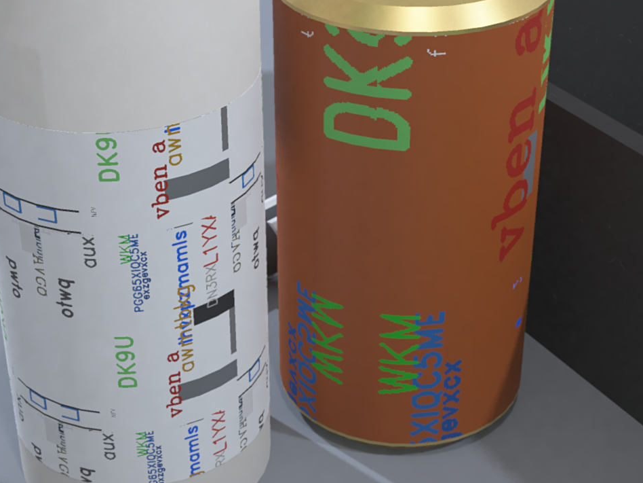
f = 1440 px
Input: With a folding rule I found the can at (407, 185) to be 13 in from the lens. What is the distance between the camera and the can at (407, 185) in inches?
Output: 13 in
